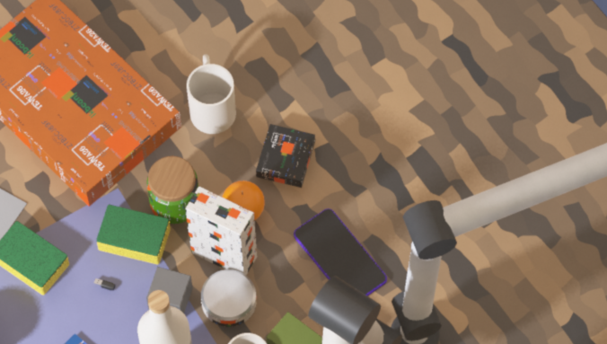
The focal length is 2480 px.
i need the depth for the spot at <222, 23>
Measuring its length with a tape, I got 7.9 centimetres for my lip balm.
406 centimetres
